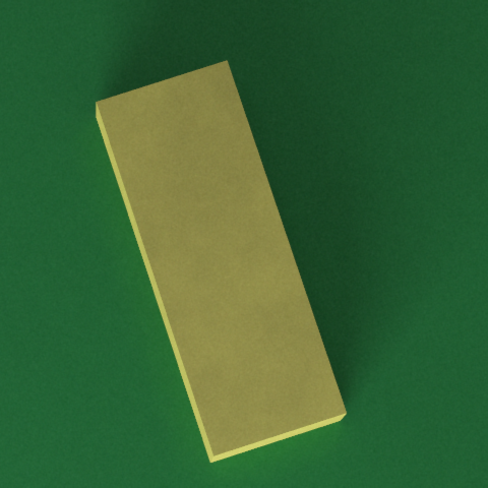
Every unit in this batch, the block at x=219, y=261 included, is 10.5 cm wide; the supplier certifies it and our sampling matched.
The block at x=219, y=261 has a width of 10.5 cm.
